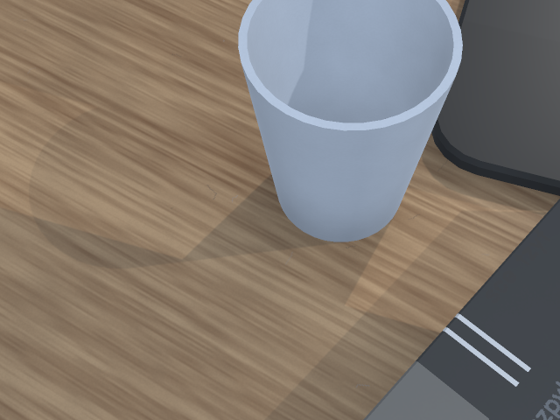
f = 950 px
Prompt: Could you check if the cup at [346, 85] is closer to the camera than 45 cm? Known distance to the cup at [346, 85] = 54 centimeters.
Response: No

